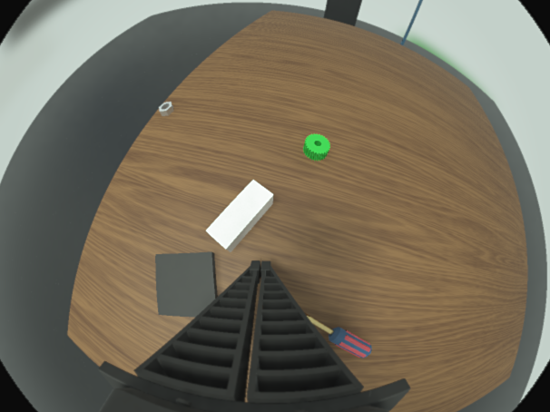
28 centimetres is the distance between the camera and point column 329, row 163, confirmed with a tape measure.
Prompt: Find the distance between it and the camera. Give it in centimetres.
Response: In camera coordinates, point column 329, row 163 has a depth of 28 centimeters.

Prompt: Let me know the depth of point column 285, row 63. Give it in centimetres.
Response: In camera coordinates, point column 285, row 63 has a depth of 38.4 centimeters.

